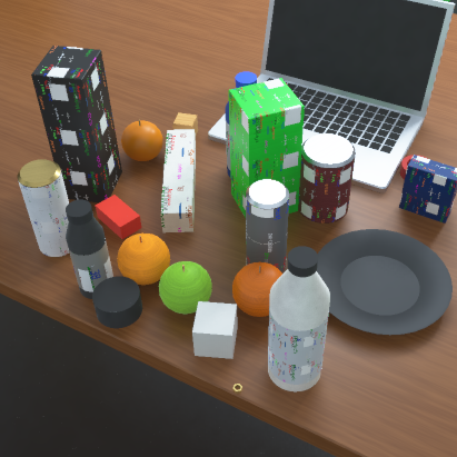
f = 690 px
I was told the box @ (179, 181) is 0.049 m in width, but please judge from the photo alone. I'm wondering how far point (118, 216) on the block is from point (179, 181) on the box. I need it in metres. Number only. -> 0.101
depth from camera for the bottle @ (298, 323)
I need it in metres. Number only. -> 0.696
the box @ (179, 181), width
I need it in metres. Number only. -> 0.044
